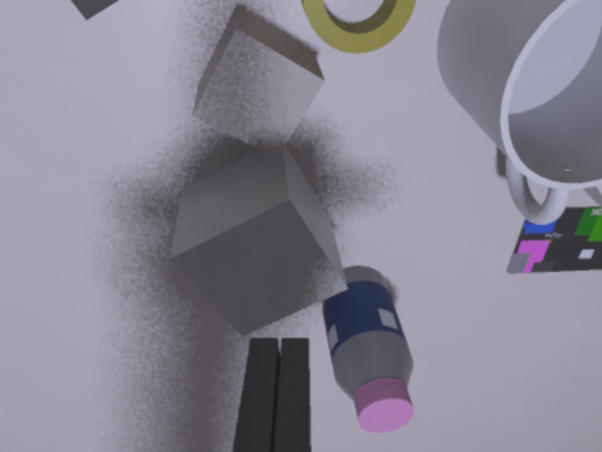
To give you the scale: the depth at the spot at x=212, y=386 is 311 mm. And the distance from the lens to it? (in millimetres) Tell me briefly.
Depth: 311 mm.
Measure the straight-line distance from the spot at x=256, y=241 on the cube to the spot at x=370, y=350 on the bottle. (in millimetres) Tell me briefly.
It comes to 75 mm.
